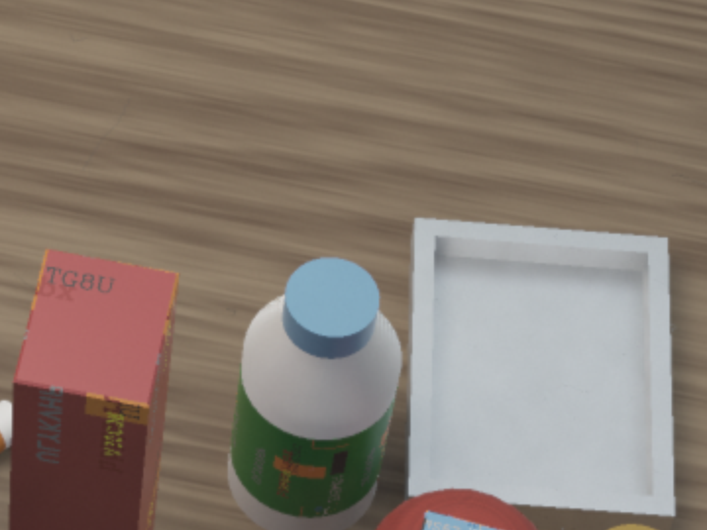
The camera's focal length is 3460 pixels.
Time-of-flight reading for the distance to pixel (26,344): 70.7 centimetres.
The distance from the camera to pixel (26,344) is 70.7 centimetres.
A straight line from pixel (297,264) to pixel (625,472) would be 10.1 centimetres long.
